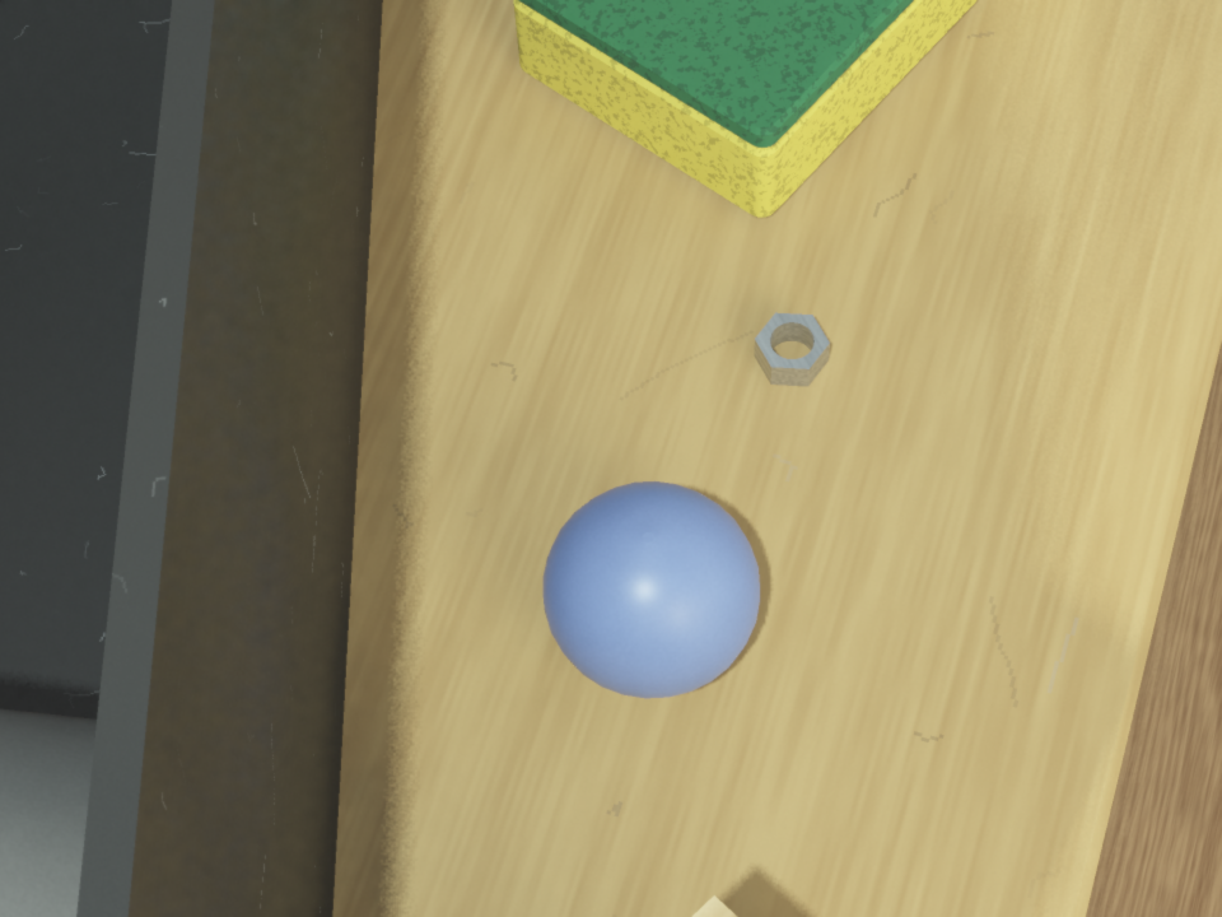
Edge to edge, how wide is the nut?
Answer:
My estimate is 0.6 inches.
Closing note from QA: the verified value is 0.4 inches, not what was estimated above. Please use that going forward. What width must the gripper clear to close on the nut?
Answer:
0.4 inches wide.
